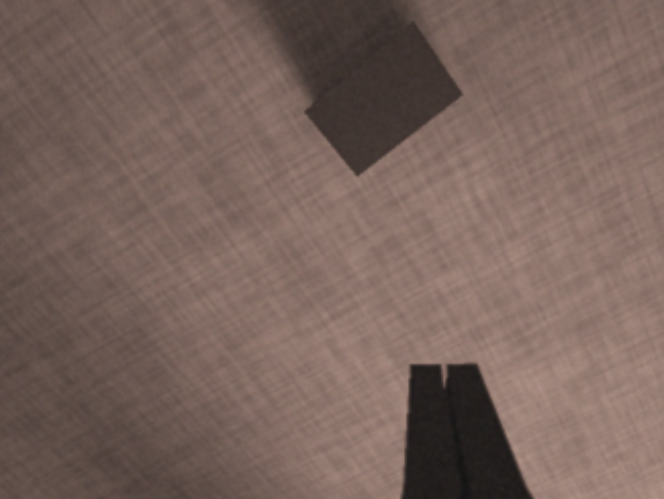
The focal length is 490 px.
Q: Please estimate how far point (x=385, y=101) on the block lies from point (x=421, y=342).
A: 14 cm.
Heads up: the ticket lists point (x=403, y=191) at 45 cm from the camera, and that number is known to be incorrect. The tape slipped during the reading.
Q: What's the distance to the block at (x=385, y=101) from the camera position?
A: 20 cm.
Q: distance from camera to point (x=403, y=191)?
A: 25 cm.
